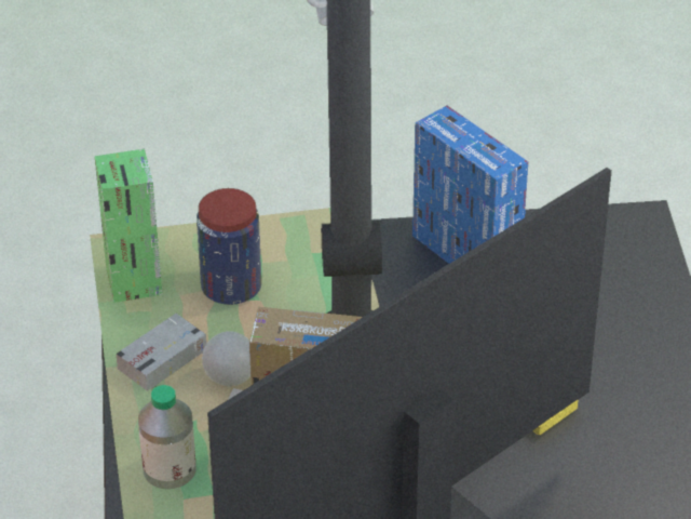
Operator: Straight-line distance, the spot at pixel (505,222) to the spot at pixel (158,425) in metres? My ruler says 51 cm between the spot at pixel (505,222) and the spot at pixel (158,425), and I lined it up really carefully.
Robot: Based on your figure, 0.51 metres.
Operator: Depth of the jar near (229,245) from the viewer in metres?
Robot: Depth: 2.55 metres.
